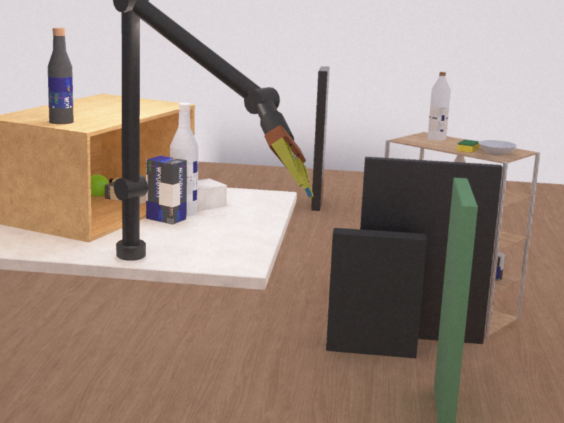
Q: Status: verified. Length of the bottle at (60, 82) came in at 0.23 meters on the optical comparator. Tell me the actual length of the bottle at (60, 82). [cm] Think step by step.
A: Physical span = 23.0 cm, as given
No estimate is needed, so the answer is 23.0 cm.
